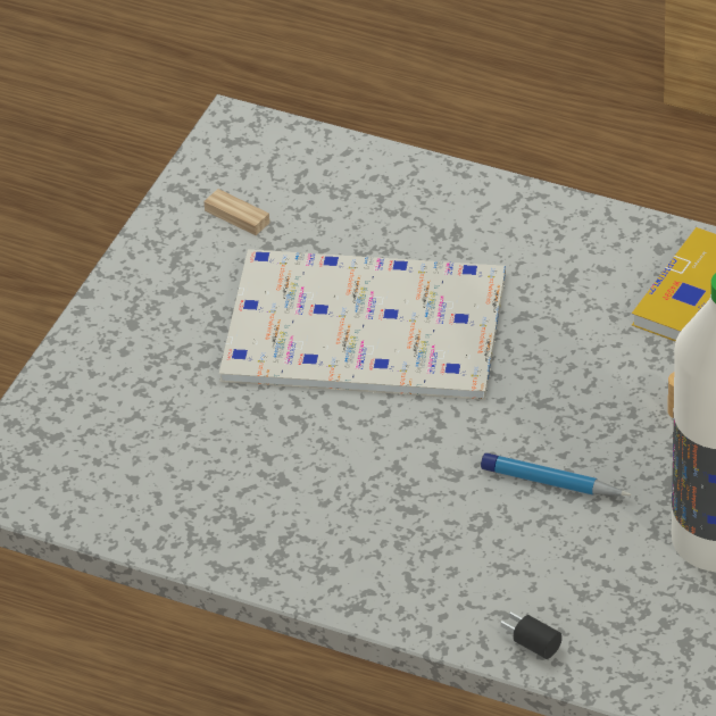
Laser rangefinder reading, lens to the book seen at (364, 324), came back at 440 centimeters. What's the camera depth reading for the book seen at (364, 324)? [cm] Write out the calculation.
Depth ≈ 440.0 cm (your figure)
There's nothing to calculate: the depth is 440.0 cm.
